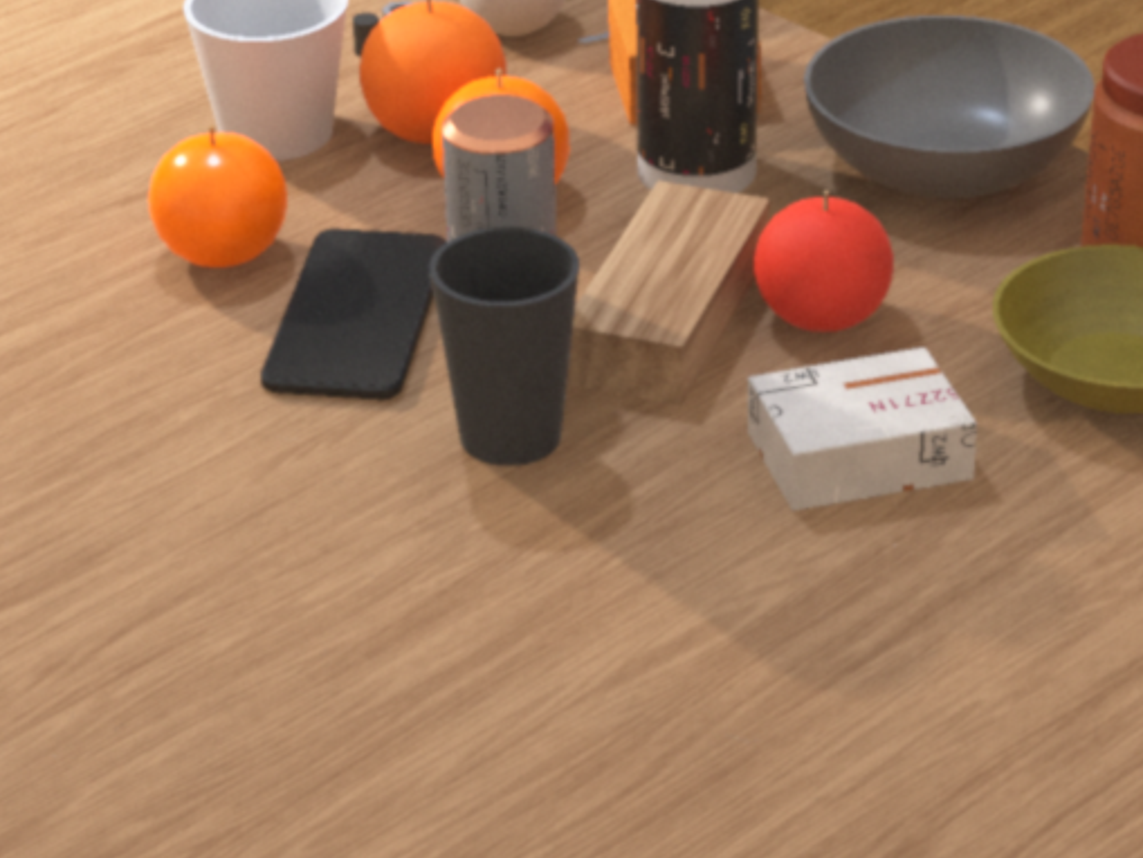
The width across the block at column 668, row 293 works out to 0.07m.
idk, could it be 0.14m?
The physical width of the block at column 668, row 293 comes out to 0.07m.
